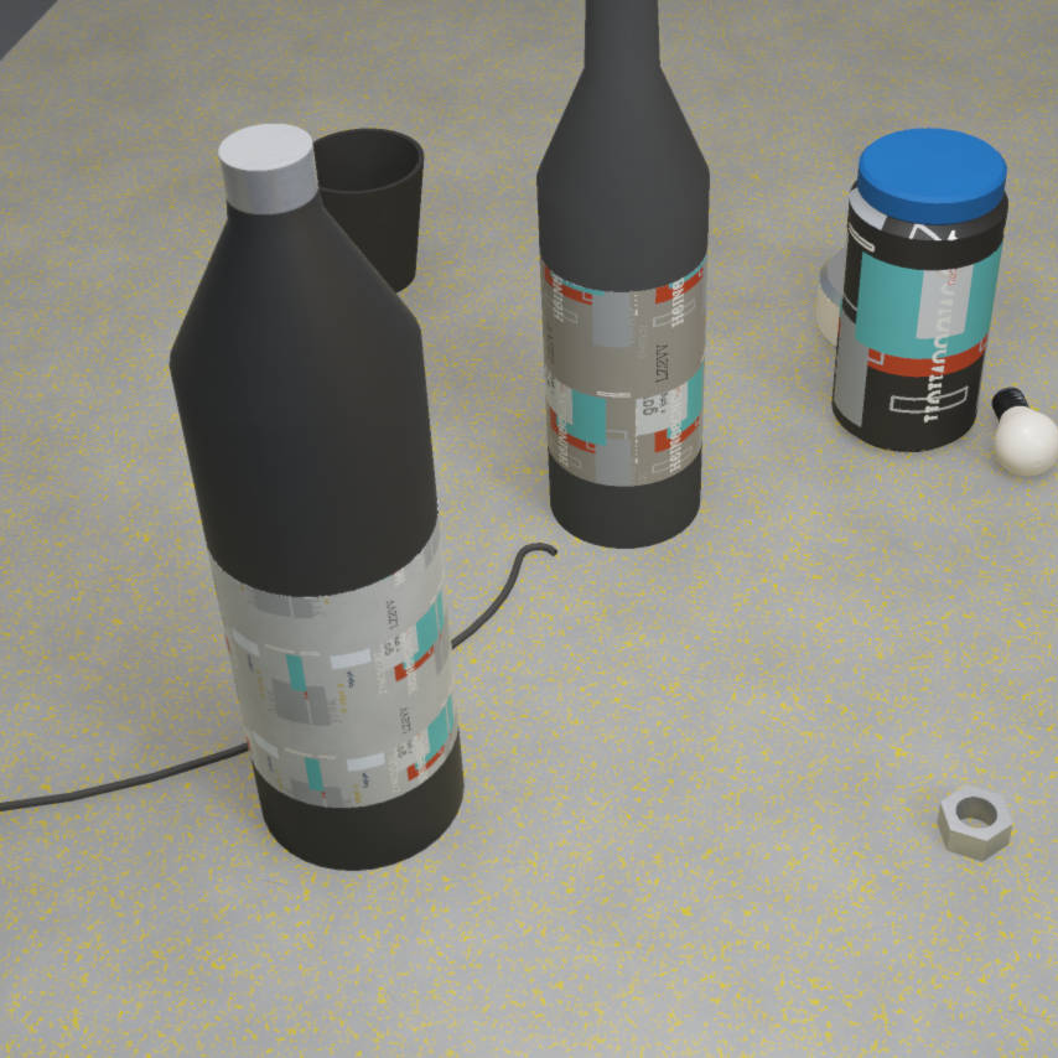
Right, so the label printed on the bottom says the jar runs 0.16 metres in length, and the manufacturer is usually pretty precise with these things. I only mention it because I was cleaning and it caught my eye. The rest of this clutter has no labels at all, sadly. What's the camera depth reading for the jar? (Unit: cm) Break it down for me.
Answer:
True span = 16.0 cm (your figure)
Endpoints: (906, 451), (935, 129)
Apparent span = √((935 − 906)² + (451 − 129)²) = 323 px
Focal length ≈ 1830 px
Depth = focal length × true span / apparent span = 1830 × 16.0 / 323 = 90.7 cm
